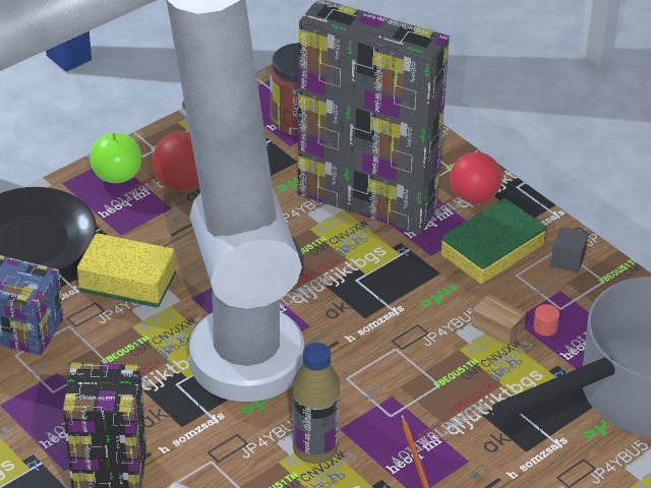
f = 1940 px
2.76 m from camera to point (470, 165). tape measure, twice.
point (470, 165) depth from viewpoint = 2.76 m
